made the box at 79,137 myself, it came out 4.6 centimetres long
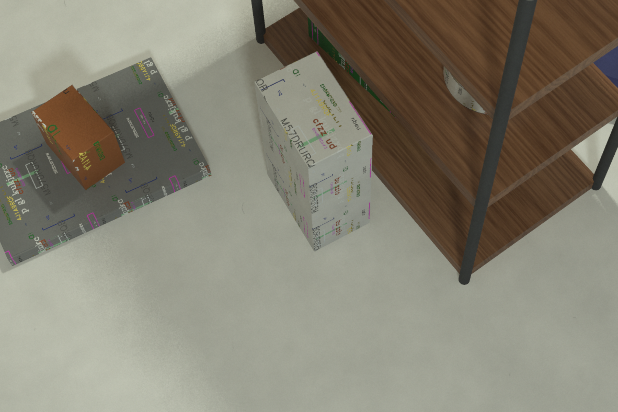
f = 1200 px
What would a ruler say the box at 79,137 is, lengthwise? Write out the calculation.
True span ≈ 4.6 cm (your figure)
There's nothing to calculate: the length is 4.6 cm.
